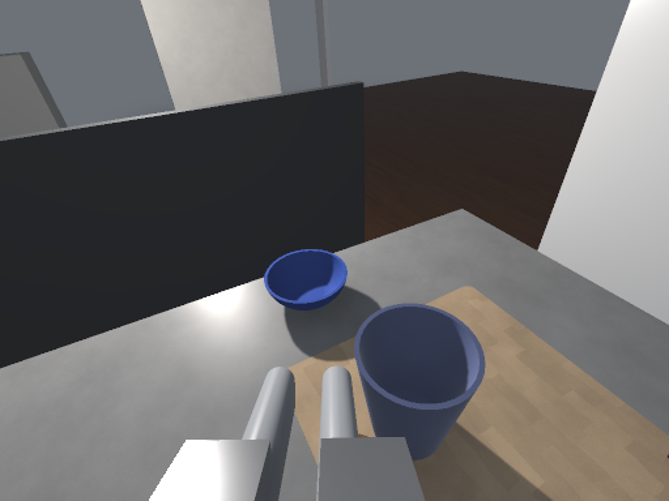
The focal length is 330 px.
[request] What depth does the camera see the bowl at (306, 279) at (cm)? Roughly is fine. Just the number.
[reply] 37
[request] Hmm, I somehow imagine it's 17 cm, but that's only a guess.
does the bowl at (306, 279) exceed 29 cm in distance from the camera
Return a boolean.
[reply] True
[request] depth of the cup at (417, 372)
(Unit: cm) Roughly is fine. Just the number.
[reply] 25
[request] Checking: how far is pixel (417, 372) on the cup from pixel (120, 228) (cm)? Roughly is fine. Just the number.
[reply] 55
